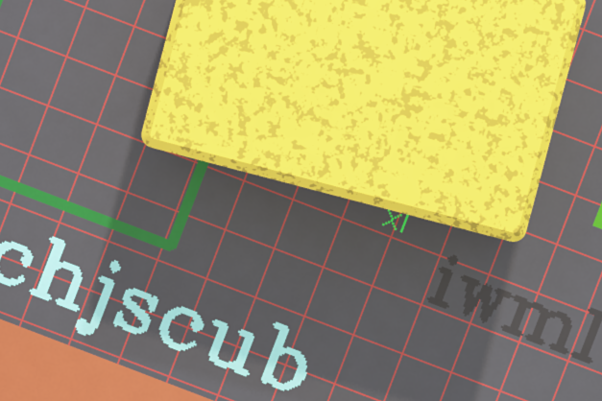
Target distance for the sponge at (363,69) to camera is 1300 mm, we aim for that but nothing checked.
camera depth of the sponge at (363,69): 515 mm.
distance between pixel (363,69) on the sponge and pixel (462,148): 27 mm.
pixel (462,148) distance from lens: 516 mm.
